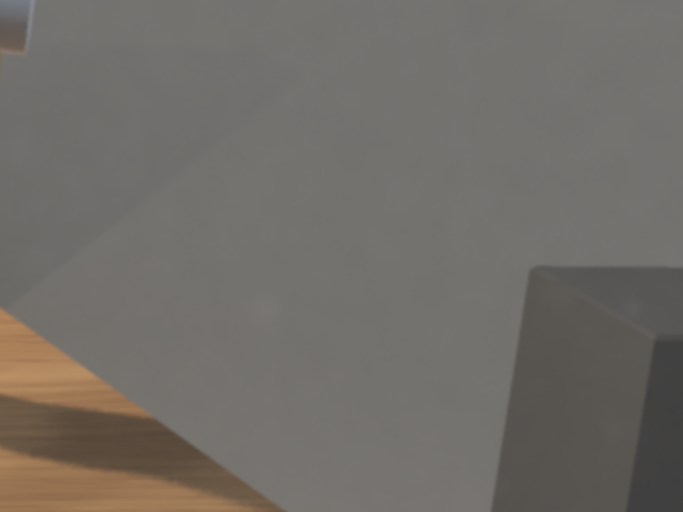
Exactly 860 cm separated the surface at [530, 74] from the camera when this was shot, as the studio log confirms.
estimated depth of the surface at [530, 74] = 860 cm
